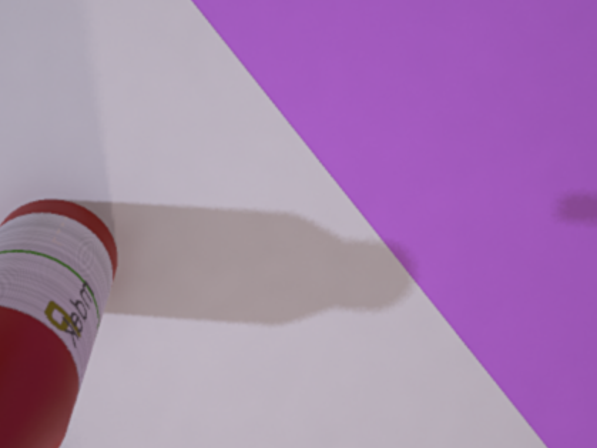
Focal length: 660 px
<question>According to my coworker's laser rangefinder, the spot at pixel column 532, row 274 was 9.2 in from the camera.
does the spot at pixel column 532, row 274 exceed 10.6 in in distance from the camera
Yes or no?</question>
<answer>No.</answer>
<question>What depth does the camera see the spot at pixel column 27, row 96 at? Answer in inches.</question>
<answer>7.5 in.</answer>
